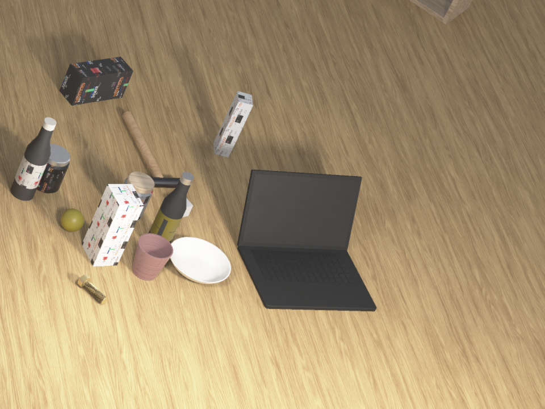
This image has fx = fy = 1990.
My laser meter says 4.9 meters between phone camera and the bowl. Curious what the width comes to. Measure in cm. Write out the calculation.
Distance ~ 490.0 cm, as given
Edges: (172, 247), (228, 275)
Apparent size = sqrt((228 - 172)**2 + (275 - 247)**2) = 63 px
Physical size = distance * apparent size / focal length = 490.0 * 63 / 1990 = 15.5 cm
